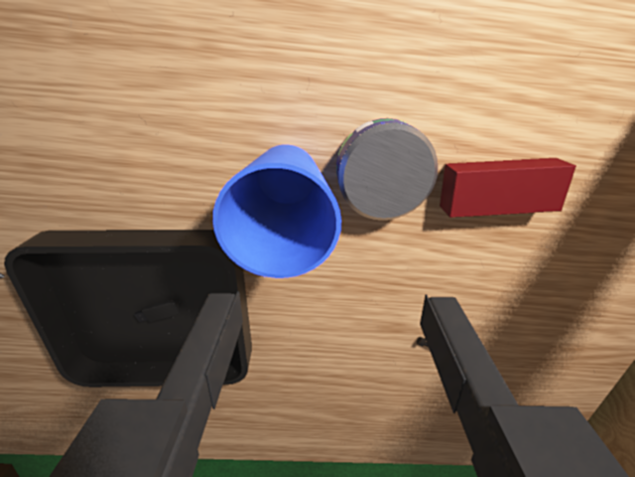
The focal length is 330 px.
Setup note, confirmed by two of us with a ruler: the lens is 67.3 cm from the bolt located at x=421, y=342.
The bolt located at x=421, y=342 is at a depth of 67.3 cm.
